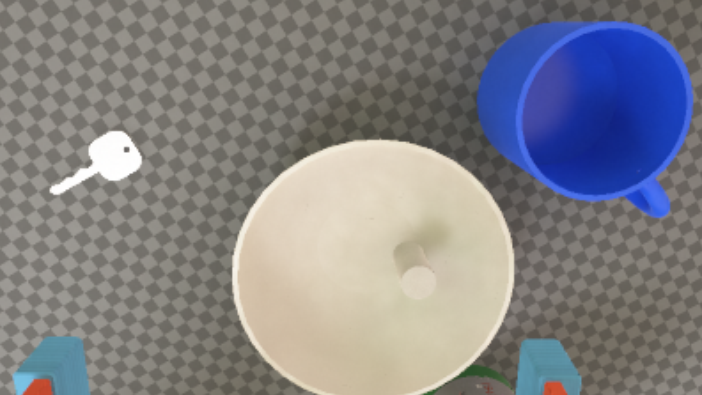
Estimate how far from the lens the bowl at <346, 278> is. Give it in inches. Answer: 16.3
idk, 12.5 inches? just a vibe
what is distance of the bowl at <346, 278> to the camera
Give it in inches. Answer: 16.3
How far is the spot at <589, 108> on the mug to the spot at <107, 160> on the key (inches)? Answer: 11.5
